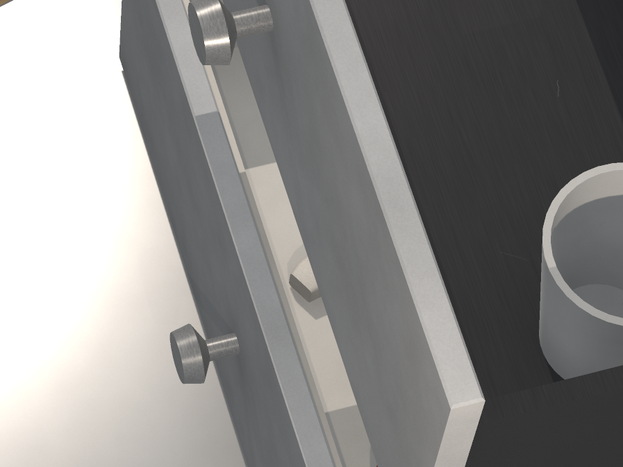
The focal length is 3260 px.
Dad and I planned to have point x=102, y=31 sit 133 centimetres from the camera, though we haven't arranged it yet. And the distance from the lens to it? About 163 centimetres
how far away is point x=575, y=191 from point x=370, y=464 About 38 centimetres
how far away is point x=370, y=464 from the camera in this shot About 153 centimetres
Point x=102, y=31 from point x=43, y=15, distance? About 3 centimetres
